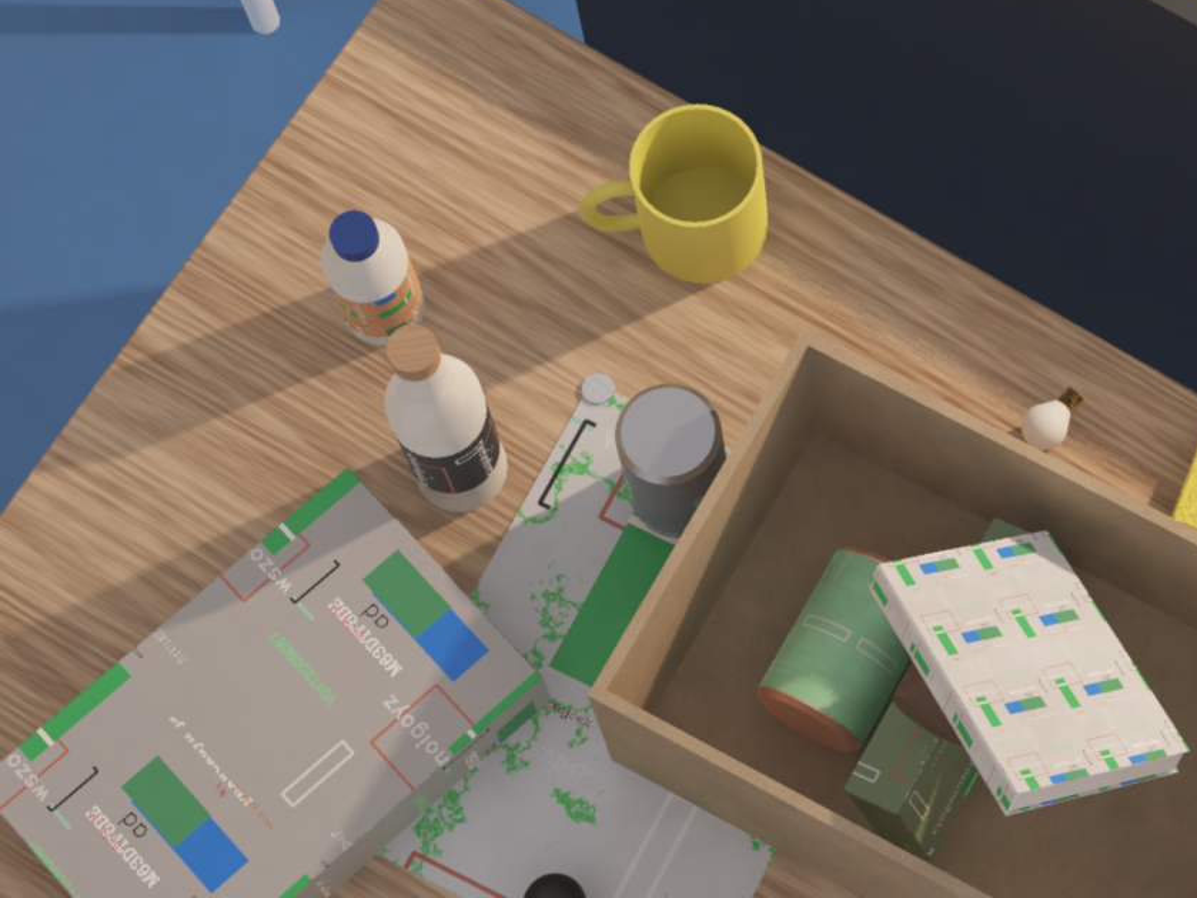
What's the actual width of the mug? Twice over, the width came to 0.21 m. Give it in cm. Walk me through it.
Actual size ≈ 21.0 cm (your figure)
No estimate is needed, so the answer is 21.0 cm.
